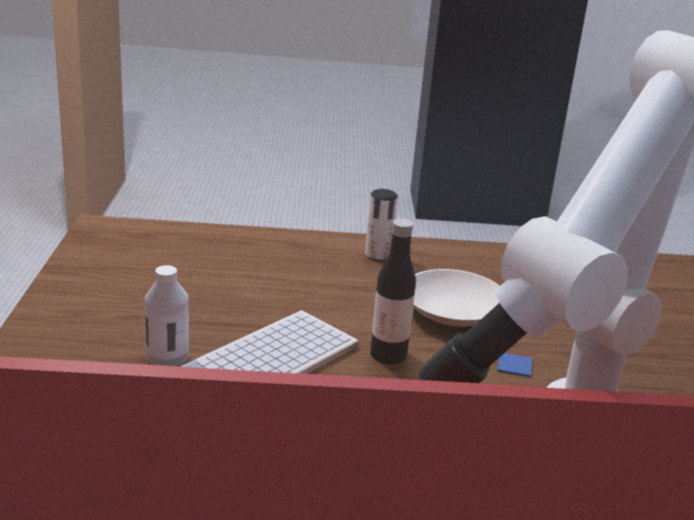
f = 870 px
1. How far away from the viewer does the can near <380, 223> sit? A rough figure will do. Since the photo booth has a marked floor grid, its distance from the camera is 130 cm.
130 cm
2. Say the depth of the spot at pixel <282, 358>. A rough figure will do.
104 cm
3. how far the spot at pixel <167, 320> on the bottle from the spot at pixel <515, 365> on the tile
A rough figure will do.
43 cm
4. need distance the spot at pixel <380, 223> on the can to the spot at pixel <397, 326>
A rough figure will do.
29 cm
